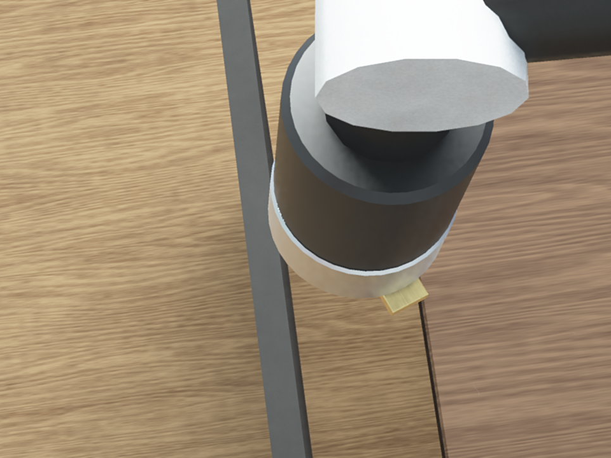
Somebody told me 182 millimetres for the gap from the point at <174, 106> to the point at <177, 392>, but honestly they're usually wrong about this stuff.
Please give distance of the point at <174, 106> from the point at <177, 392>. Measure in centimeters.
~38.1 centimeters

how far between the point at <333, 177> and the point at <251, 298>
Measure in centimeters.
~120.5 centimeters

